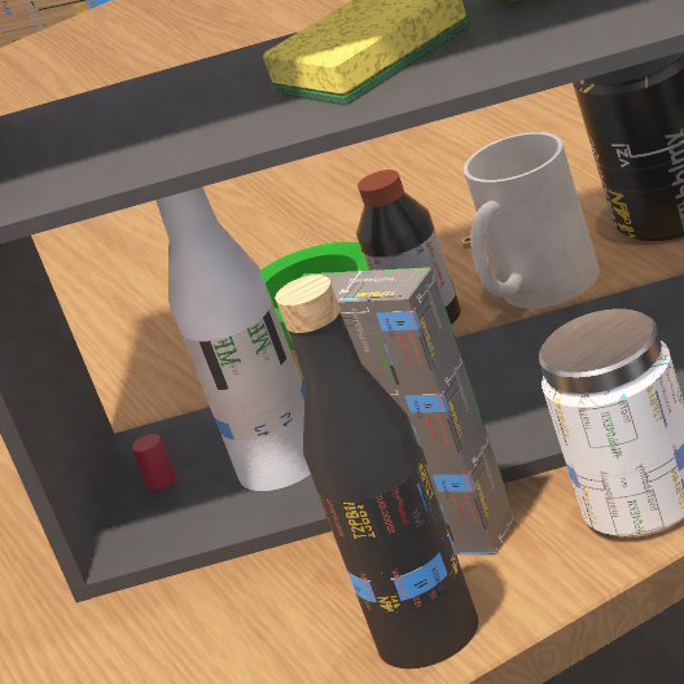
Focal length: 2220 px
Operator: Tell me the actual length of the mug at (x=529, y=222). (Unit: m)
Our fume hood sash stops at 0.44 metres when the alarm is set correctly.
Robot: 0.12
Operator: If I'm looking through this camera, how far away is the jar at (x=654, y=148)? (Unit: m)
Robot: 1.57
